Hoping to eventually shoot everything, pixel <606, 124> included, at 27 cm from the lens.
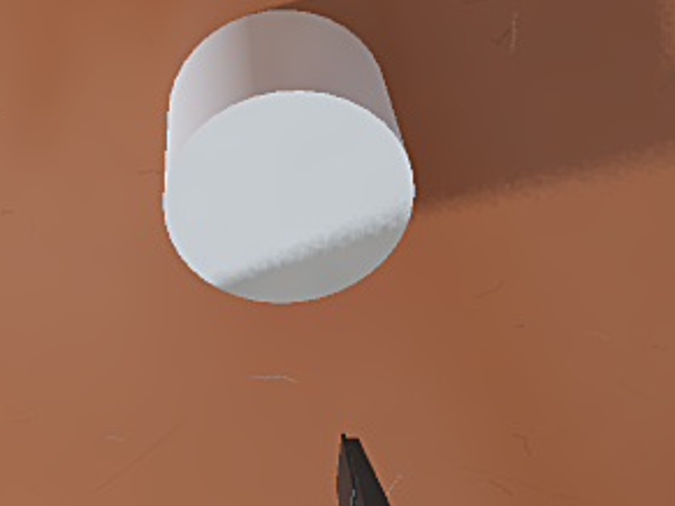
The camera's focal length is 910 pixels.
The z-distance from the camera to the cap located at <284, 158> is 15.5 cm.
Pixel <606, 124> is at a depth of 19.6 cm.
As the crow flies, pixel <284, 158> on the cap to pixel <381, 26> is 3.8 cm.
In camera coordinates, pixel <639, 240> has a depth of 21.5 cm.
